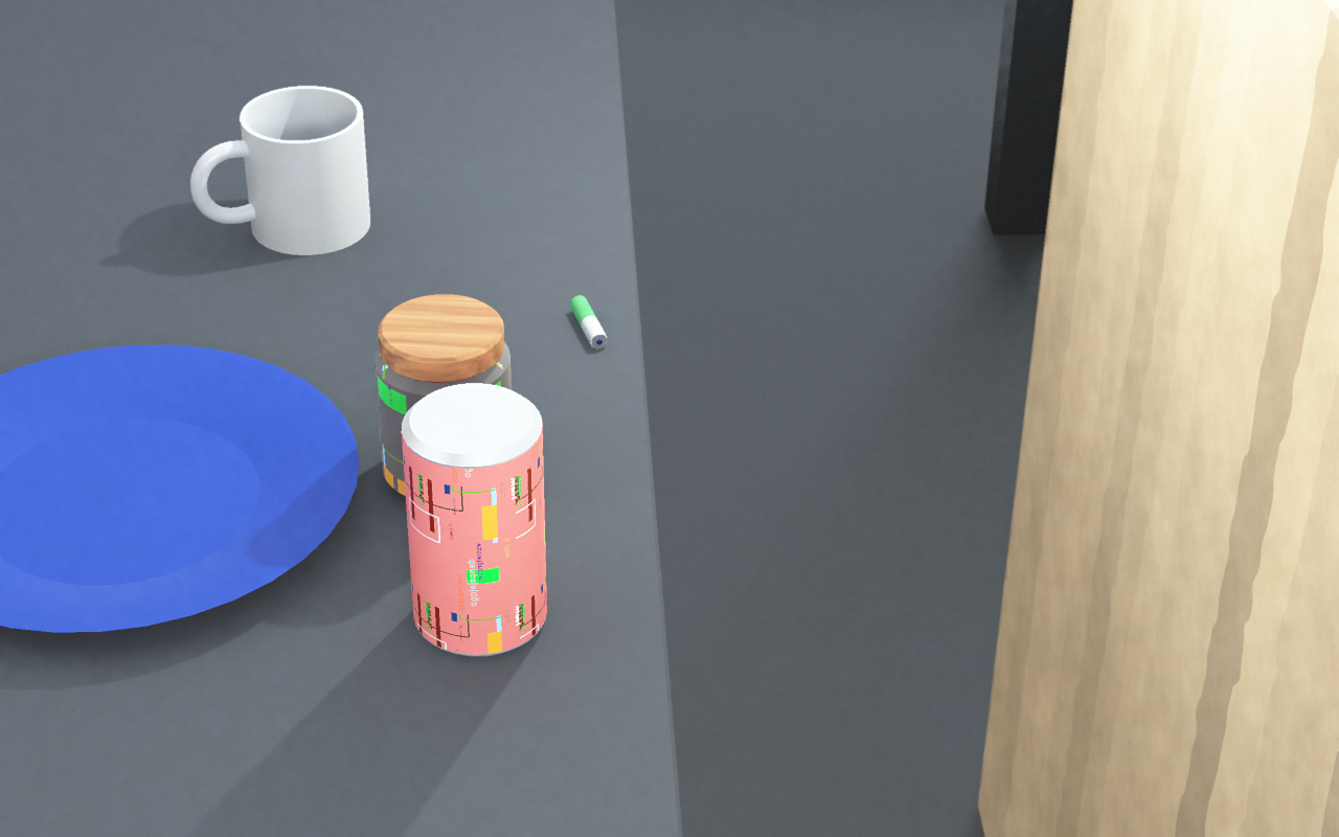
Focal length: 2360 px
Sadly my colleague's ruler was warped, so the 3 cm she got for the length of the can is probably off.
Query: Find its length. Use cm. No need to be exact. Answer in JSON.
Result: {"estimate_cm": 13}
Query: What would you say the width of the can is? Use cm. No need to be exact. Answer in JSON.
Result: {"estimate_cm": 6}
